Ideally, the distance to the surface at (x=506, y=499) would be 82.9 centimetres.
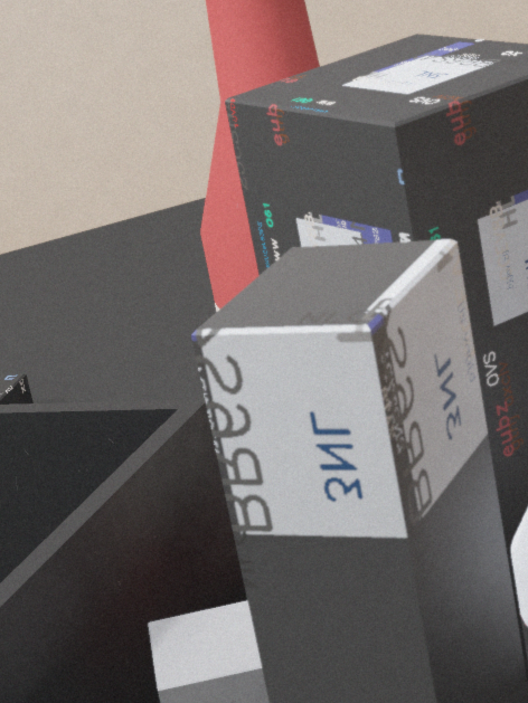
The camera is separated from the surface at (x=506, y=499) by 51.6 centimetres.
